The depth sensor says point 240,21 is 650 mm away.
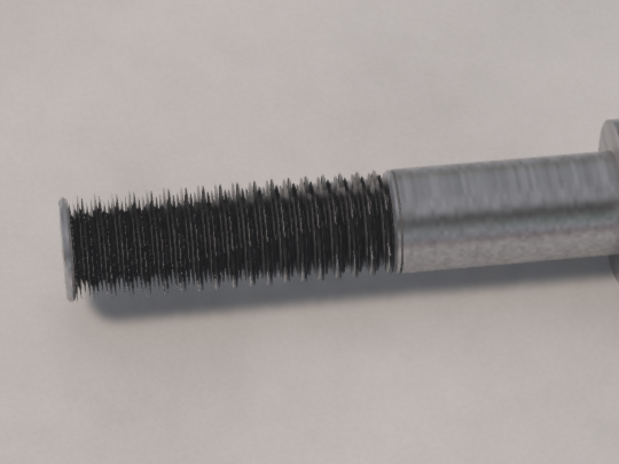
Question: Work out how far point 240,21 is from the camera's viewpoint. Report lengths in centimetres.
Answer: 65 cm

